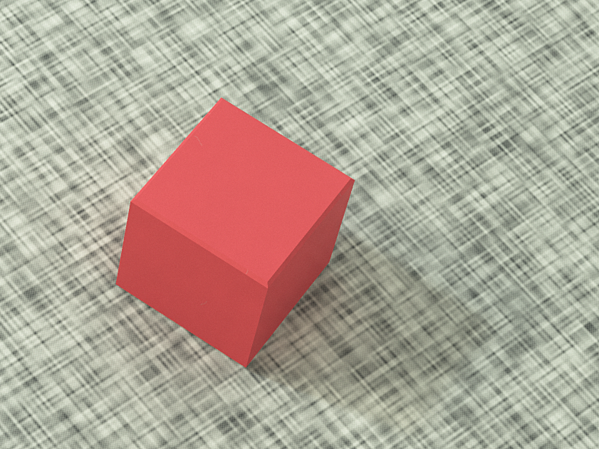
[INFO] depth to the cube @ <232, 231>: 85.4 cm.
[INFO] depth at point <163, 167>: 86.5 cm.
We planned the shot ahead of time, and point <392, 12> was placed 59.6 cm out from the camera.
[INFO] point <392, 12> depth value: 59.6 cm.
